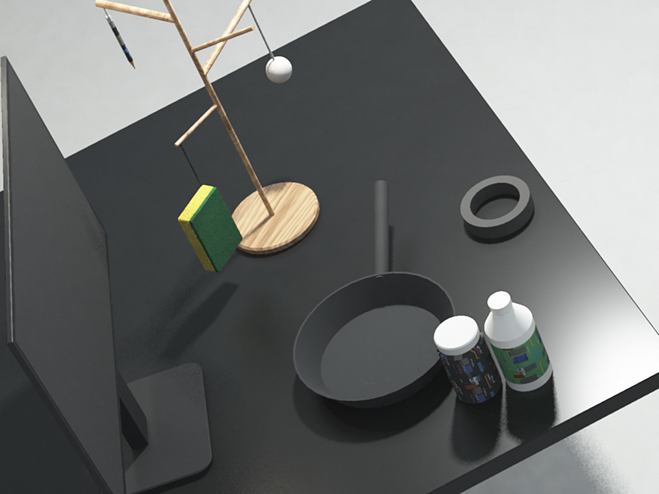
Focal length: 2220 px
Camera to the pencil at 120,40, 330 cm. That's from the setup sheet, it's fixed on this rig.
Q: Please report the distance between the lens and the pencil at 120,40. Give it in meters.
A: 3.3 m
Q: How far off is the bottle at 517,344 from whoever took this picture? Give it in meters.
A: About 2.97 m
